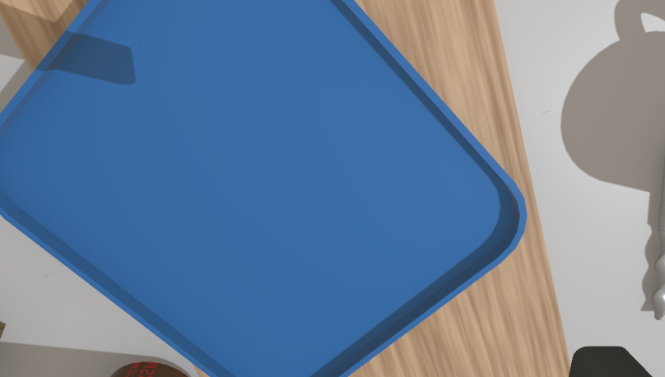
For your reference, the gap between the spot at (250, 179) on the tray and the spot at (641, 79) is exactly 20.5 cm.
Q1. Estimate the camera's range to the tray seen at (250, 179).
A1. 25.6 cm

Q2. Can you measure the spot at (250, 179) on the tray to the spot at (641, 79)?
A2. 20.5 cm

